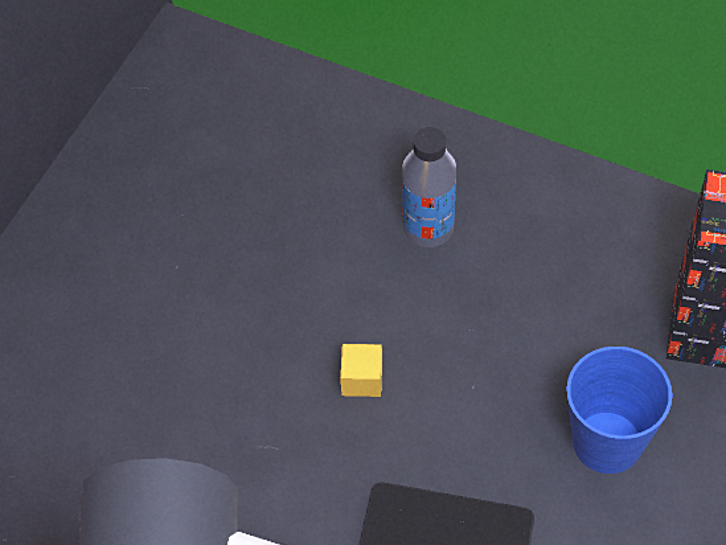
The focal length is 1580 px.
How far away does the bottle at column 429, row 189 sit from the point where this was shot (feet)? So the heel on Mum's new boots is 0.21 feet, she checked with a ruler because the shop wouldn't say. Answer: 4.8
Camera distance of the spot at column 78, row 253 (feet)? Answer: 5.1
